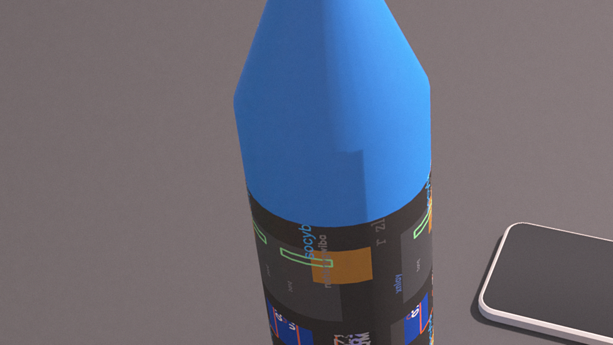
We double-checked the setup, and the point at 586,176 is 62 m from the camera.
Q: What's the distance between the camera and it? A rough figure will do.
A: About 62 cm, going by the photo. Is 62 m a typo?
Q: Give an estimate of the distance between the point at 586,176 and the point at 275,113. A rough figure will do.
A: approx. 32 cm
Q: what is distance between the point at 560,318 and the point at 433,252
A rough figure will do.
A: approx. 9 cm
